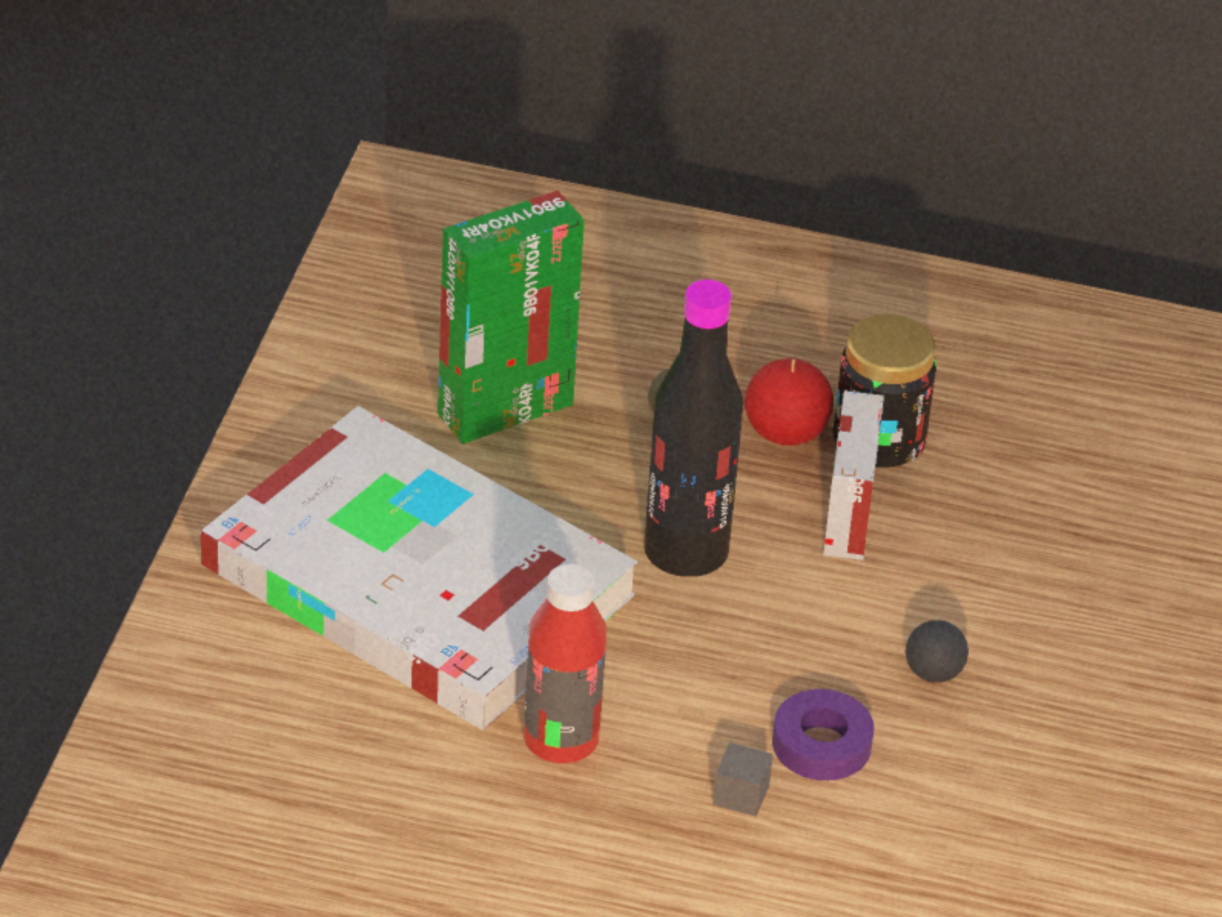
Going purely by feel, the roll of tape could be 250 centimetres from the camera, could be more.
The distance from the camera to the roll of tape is 279 centimetres.
